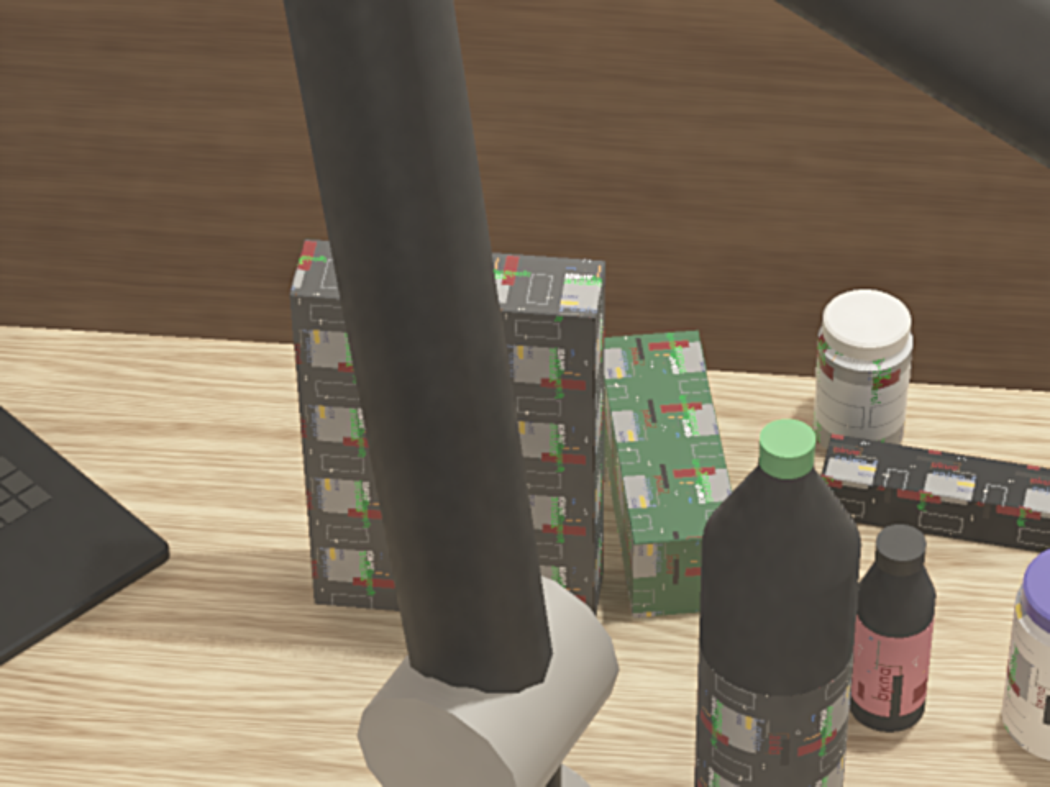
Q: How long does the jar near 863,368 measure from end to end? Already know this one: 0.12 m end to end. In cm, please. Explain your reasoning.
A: Physical size = 12.0 cm (given)
So the length is 12.0 cm.
